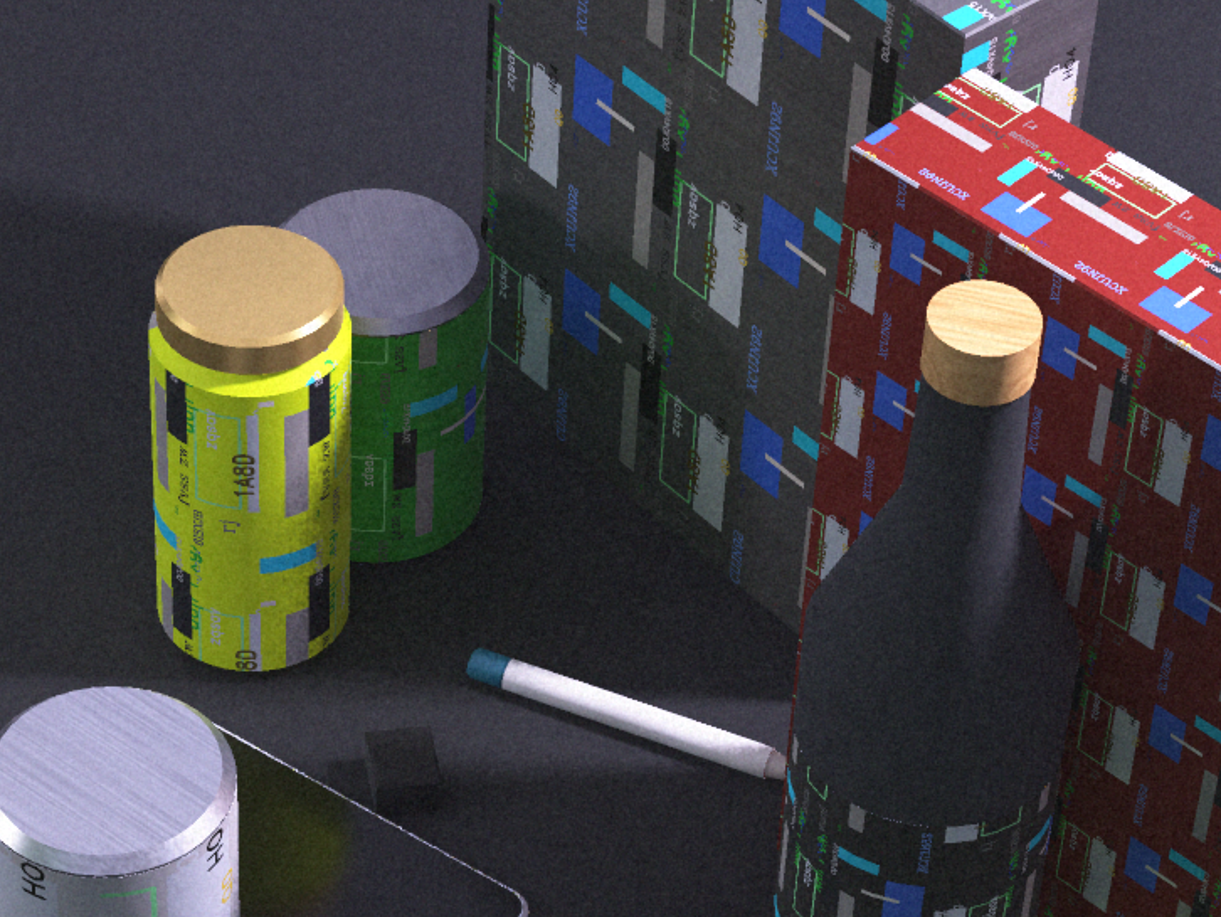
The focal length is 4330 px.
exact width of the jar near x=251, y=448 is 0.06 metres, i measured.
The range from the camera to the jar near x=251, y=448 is 1.31 metres.
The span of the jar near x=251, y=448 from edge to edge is 0.06 metres.
